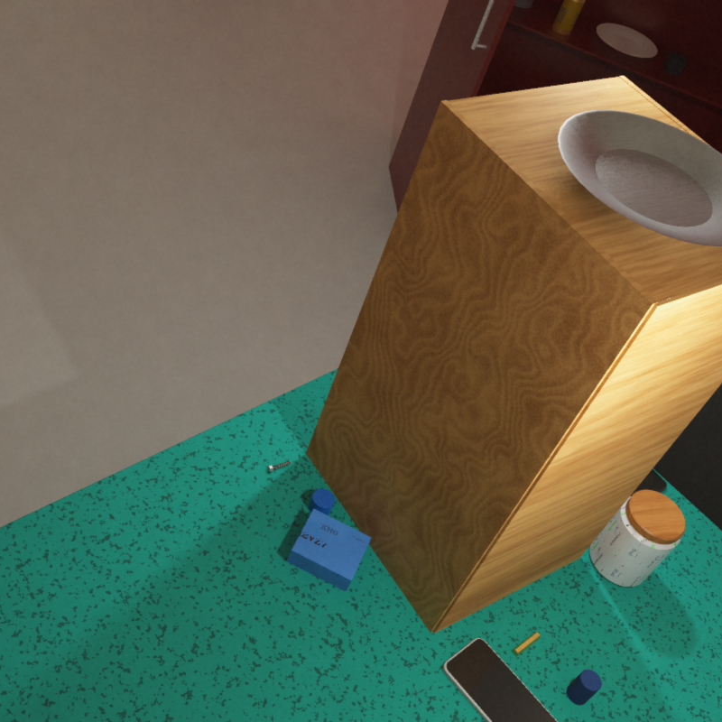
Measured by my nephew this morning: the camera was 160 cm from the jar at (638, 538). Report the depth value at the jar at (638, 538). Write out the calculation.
Depth = 160.0 cm (as stated)
So the depth is 160.0 cm.
